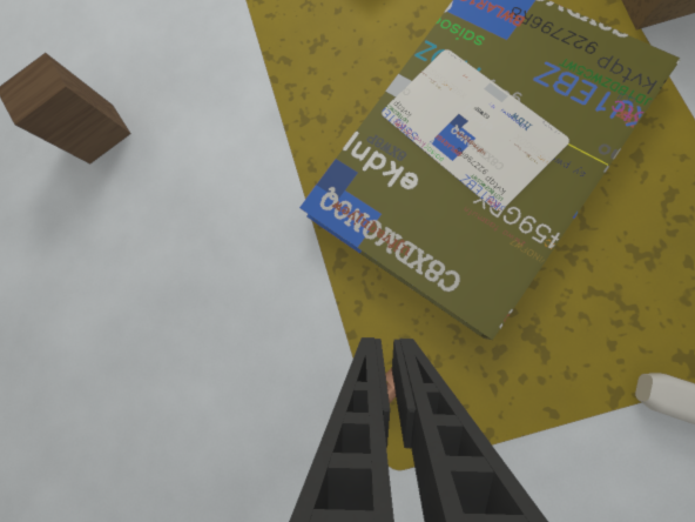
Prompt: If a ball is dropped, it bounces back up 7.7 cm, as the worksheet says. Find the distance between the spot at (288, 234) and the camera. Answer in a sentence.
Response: It's about 19.7 cm away.

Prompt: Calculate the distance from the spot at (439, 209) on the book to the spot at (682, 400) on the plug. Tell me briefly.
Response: Approximately 13.9 cm.

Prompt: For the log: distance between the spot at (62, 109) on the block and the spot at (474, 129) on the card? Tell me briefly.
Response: 23.4 cm or so.

